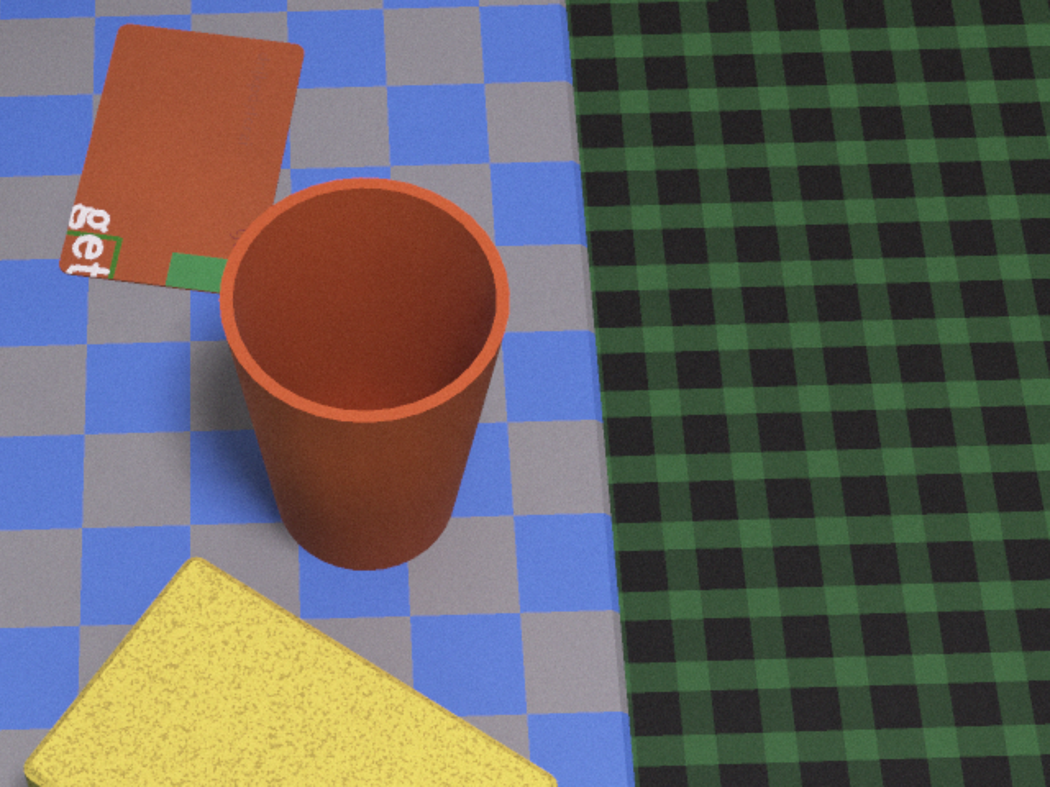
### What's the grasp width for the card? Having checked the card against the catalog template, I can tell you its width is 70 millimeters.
70 millimeters

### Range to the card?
967 millimeters

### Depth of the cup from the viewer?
873 millimeters

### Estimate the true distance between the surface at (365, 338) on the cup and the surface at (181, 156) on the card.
133 millimeters

